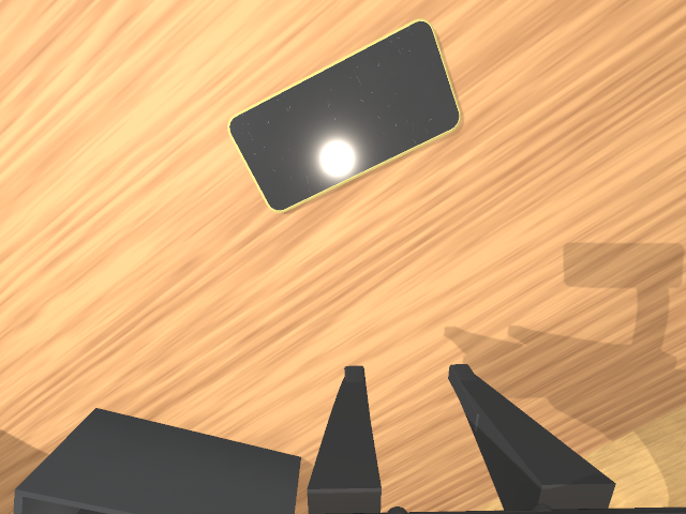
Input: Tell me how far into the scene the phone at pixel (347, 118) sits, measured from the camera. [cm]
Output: It's 20.6cm away.
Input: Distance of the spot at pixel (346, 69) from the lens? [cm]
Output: Roughly 19.8cm from the viewpoint.
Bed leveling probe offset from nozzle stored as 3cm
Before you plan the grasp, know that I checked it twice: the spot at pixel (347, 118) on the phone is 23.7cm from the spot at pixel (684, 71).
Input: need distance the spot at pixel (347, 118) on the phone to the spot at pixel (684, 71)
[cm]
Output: You said it's 23.7cm.
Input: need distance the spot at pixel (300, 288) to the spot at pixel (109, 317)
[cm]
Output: I get 16.2cm.
